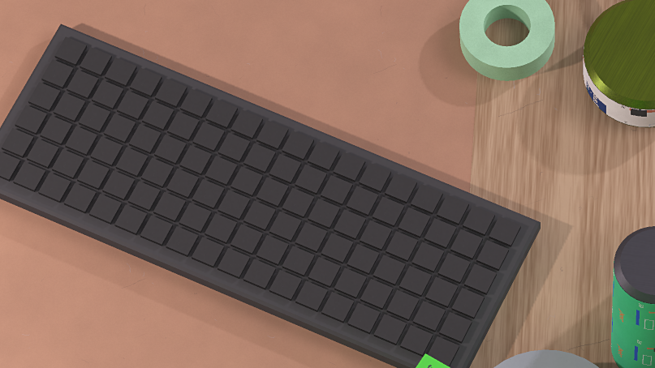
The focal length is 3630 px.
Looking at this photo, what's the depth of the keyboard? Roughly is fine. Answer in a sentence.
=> Its depth is about 2.4 m.
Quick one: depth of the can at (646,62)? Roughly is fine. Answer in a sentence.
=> That's 2.4 m.
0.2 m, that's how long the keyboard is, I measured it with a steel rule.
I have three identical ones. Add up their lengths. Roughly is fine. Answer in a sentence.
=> That would be 0.6 m.
